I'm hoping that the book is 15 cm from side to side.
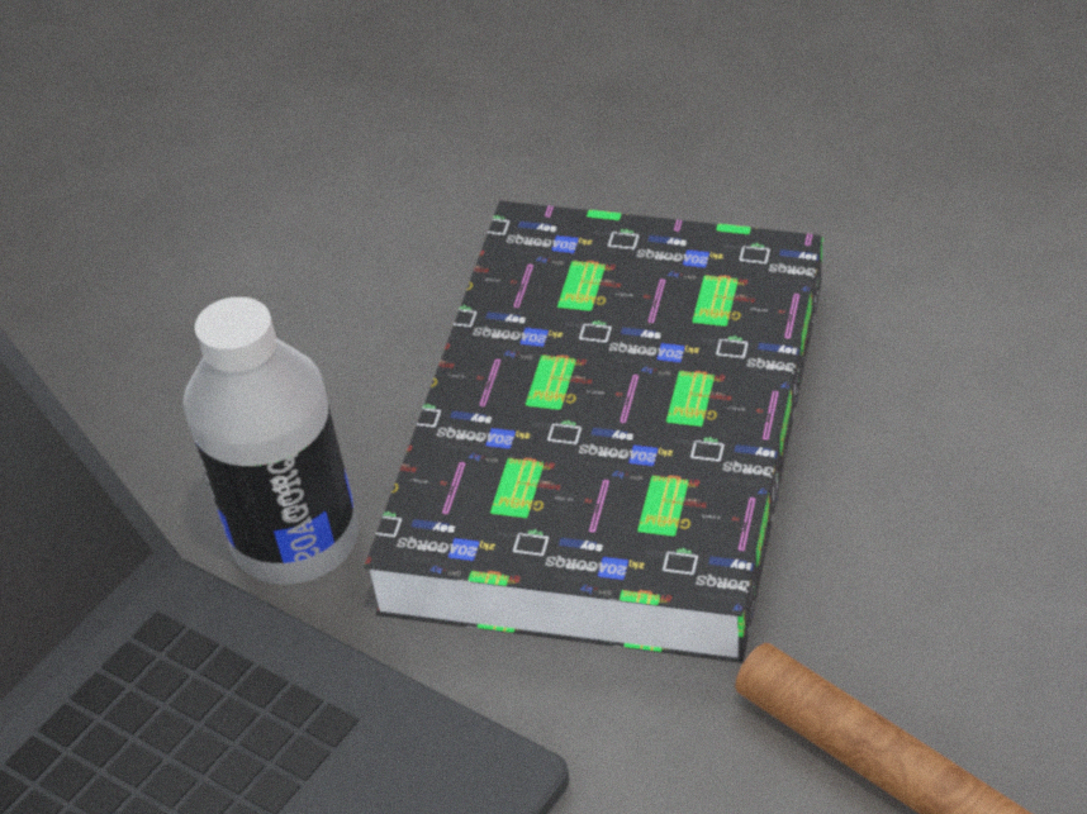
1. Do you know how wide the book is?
~17 cm
